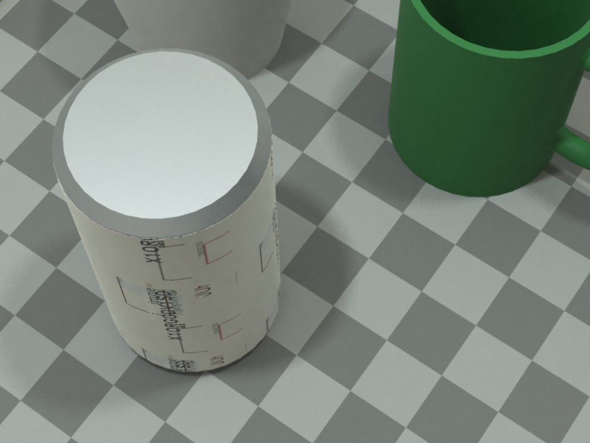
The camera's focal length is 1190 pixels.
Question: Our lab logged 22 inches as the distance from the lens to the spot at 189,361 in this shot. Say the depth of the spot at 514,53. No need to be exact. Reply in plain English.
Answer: The camera is 20 inches from the spot at 514,53.

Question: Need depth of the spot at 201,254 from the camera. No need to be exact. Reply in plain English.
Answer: It's 18 inches away.

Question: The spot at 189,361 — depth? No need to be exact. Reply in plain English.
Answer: 22 inches from the camera.

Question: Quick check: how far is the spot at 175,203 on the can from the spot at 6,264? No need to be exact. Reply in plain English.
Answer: 8 inches

